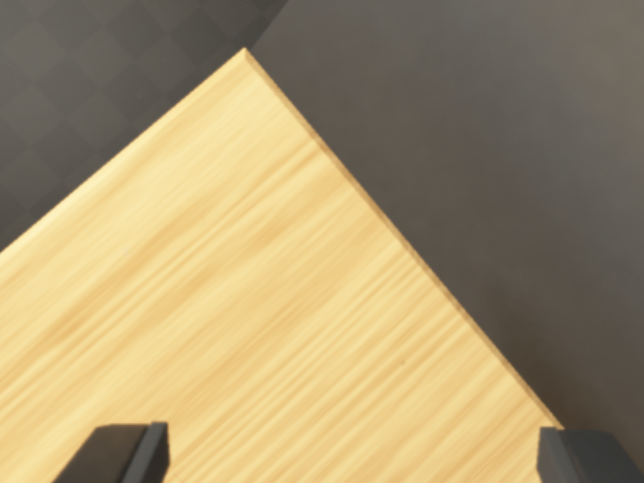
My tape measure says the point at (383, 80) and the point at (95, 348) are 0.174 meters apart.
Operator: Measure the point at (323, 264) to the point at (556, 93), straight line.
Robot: Approx. 0.076 meters
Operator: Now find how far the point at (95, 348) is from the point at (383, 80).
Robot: 0.174 meters
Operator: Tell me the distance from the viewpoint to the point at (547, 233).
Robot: Approx. 0.276 meters
